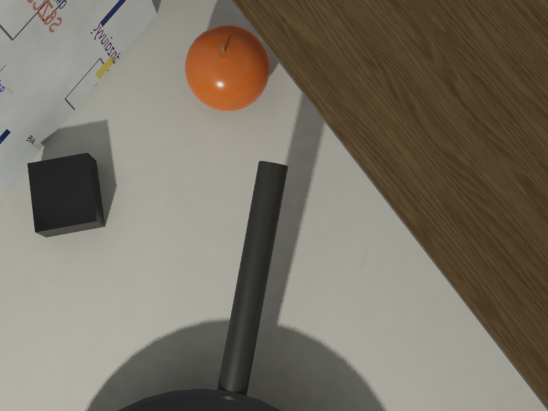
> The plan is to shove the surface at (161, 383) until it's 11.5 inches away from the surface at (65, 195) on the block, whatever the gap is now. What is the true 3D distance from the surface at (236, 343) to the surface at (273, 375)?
Looks like 2.4 inches.
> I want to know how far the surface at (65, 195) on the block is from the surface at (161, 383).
6.5 inches
